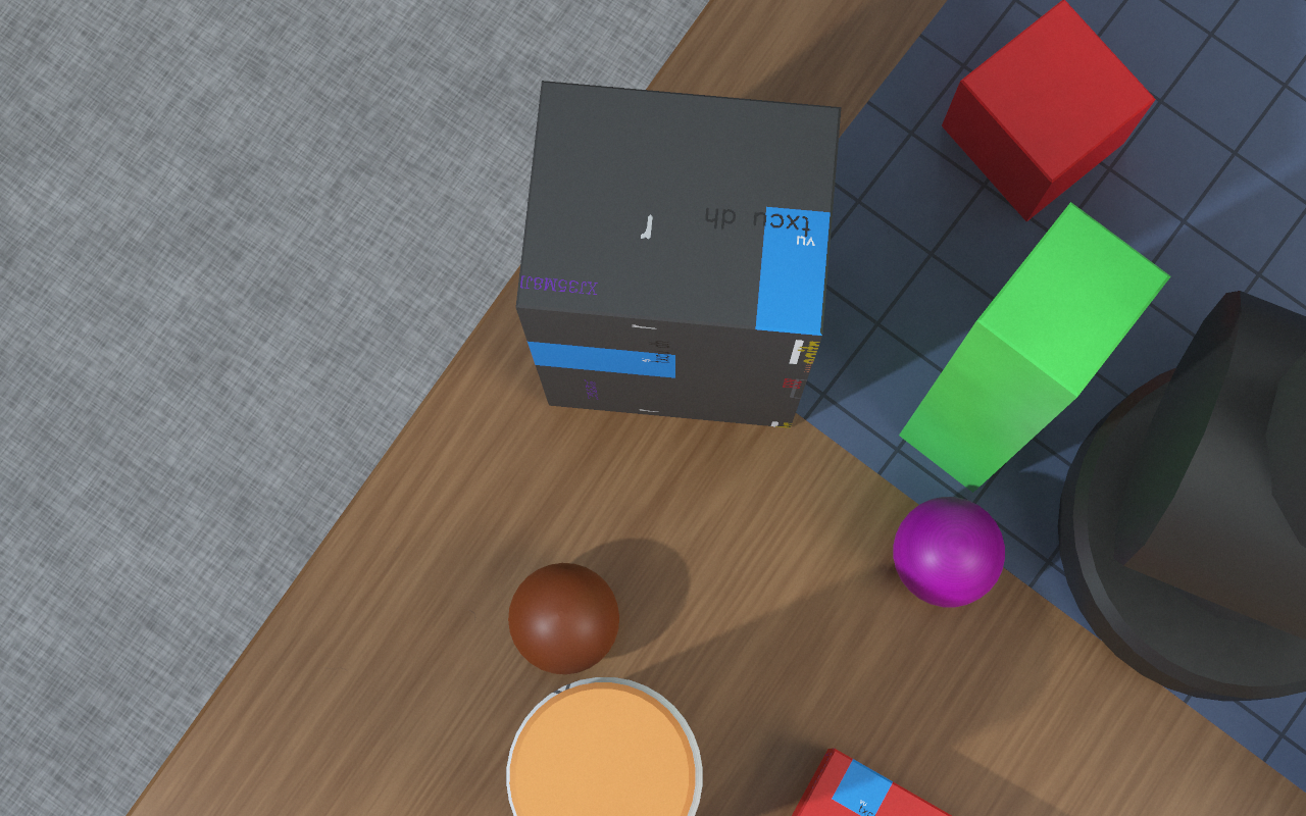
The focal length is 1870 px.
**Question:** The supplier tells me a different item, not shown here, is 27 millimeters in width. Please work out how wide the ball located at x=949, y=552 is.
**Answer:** 39 millimeters

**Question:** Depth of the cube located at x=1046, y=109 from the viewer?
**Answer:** 674 millimeters

